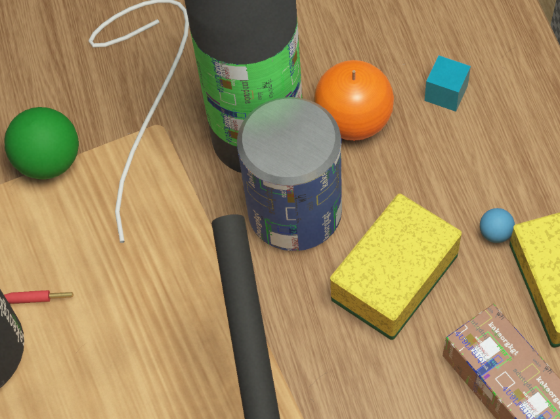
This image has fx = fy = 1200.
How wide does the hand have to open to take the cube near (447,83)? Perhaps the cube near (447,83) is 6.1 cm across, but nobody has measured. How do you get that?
Depth ≈ 97.1 cm
Edges: (428, 77), (465, 89)
Size in pixels = √((465 − 428)² + (89 − 77)²) = 39 px
Real size = depth × size in pixels ÷ focal length = 97.1 × 39 ÷ 1200 = 3.2 cm
